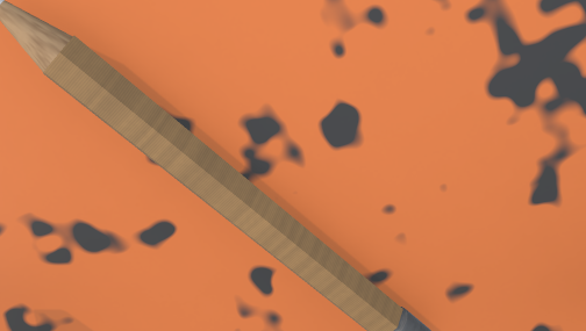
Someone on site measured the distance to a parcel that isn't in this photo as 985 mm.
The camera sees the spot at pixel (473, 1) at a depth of 95 mm.
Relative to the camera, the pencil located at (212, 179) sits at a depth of 99 mm.
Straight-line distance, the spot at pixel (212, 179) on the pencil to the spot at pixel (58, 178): 25 mm.
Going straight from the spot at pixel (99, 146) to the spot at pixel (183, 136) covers 15 mm.
